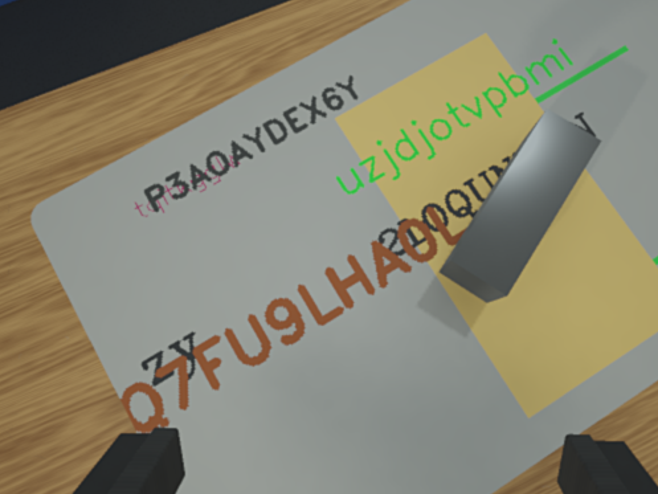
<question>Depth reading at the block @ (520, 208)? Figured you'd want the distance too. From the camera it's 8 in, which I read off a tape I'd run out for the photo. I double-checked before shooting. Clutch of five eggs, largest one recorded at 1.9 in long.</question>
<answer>8 in</answer>
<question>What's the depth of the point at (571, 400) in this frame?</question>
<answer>~8.5 in</answer>
